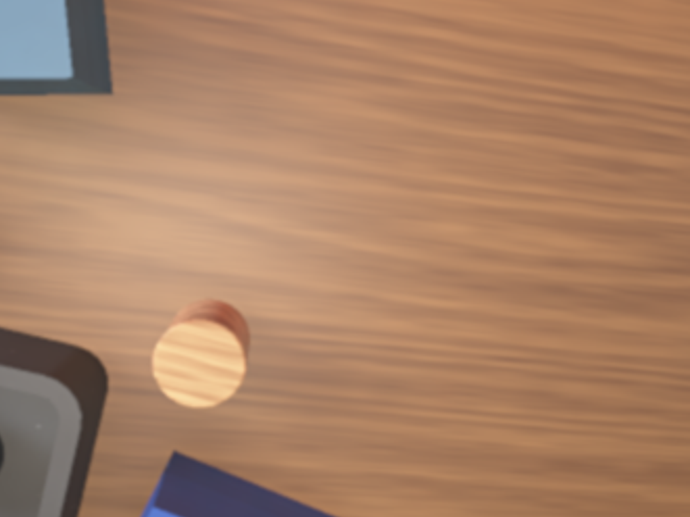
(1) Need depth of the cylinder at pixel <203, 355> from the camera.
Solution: 24.5 cm.
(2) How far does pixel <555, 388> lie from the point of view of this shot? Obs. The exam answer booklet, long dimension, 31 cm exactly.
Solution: 30.3 cm.
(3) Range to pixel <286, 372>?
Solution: 29 cm.
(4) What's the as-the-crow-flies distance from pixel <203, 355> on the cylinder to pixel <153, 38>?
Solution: 12.2 cm.
